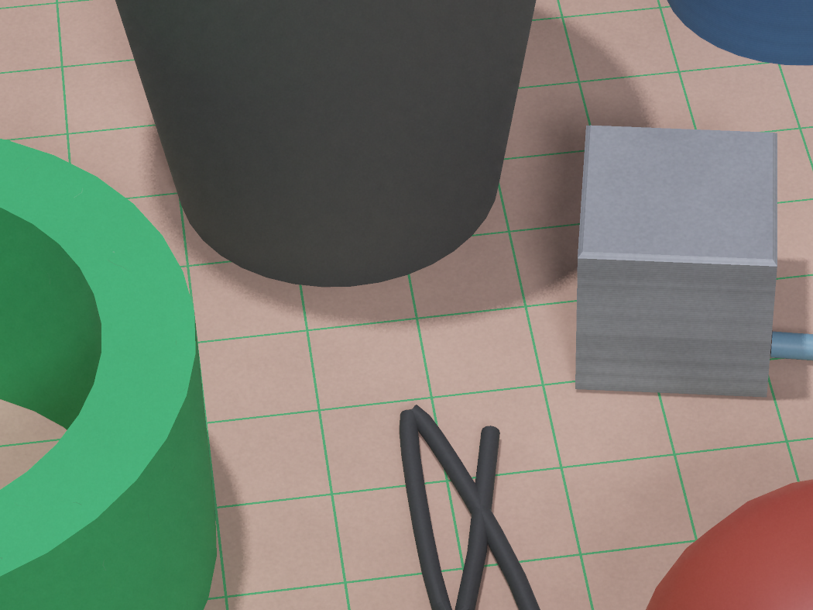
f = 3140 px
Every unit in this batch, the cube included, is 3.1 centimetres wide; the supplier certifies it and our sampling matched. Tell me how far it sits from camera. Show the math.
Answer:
Actual span: about 3.1 cm (as stated)
Endpoints: (577, 257), (776, 265)
Apparent span = sqrt((776 - 577)^2 + (265 - 257)^2) = 199 px
Depth = focal length * actual span / apparent span = 3140 * 3.1 / 199 = 48.9 cm
